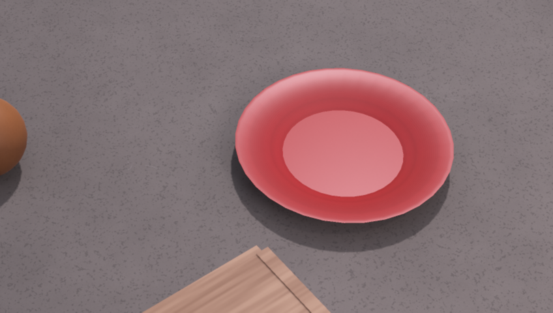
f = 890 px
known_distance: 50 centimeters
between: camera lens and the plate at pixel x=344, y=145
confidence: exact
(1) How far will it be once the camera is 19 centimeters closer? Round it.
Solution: 31 centimeters.
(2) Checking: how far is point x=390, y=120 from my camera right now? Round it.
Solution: ~51 centimeters.
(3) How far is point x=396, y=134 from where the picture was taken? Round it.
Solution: ~51 centimeters.
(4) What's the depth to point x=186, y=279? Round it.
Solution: ~44 centimeters.
